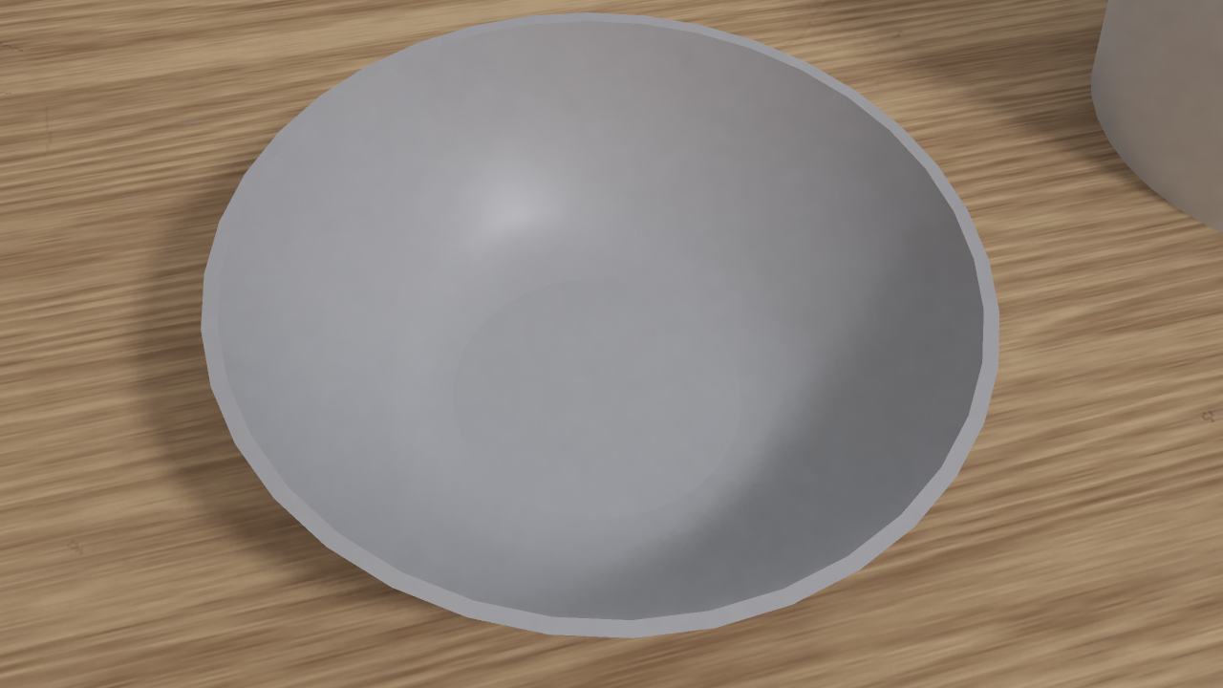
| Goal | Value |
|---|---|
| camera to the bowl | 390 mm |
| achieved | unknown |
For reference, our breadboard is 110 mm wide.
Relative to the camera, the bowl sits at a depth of 284 mm.
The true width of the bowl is 149 mm.
